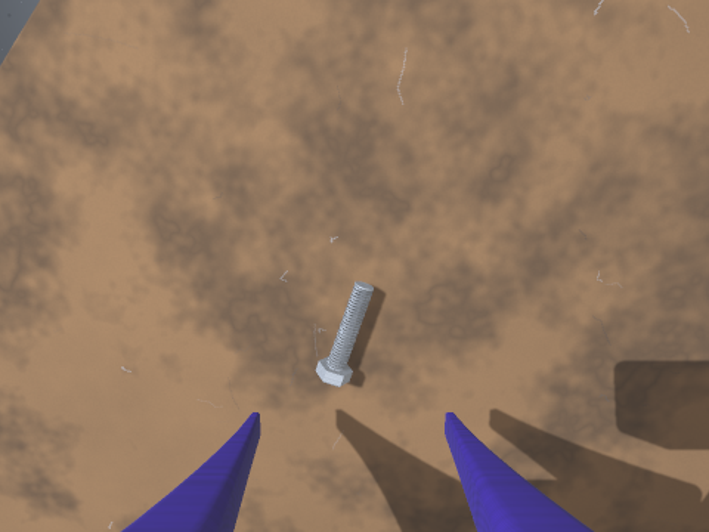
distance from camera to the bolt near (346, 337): 17.9 cm
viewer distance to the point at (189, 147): 16.9 cm
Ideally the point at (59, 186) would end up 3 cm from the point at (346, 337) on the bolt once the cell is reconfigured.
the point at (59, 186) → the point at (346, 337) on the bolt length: 12.5 cm
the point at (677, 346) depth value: 18.8 cm
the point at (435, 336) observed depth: 18.8 cm
